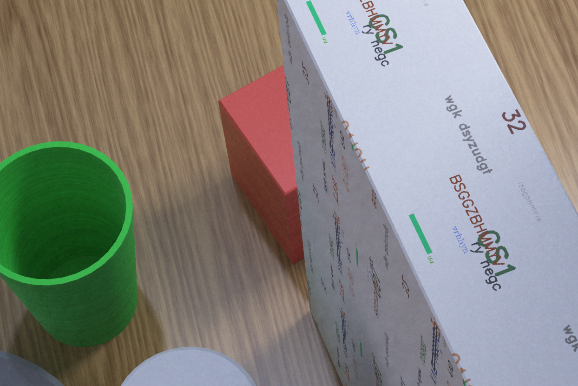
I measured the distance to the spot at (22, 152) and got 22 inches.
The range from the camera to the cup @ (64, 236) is 24 inches.
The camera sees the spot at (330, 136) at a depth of 17 inches.
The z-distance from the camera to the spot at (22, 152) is 22 inches.
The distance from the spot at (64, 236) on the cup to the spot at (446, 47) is 9 inches.
